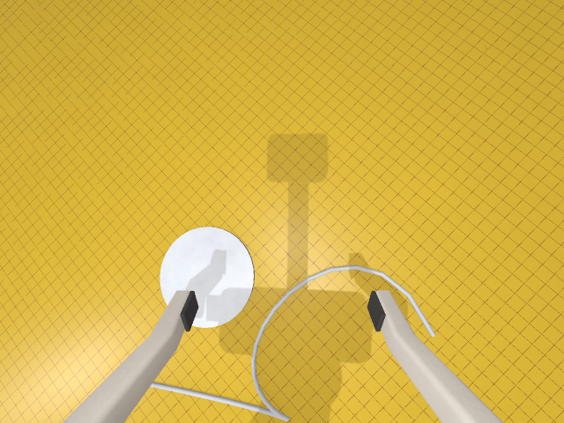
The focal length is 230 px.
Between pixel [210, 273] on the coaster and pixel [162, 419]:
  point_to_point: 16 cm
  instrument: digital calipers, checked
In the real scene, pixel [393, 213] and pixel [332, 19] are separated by 24.5 cm, point to point.
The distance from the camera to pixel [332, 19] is 27.6 cm.
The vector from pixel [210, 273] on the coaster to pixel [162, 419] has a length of 16 cm.
